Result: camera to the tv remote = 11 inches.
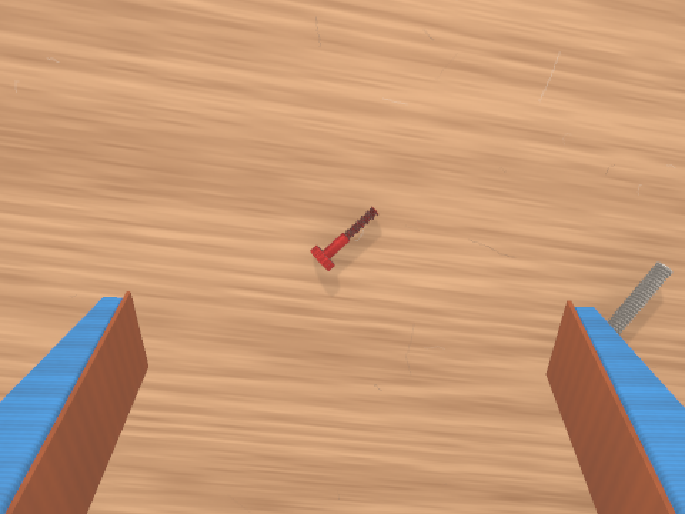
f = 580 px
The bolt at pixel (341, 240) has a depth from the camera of 6 inches.
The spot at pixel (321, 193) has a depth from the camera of 6 inches.
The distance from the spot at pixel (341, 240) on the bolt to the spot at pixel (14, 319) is 3 inches.
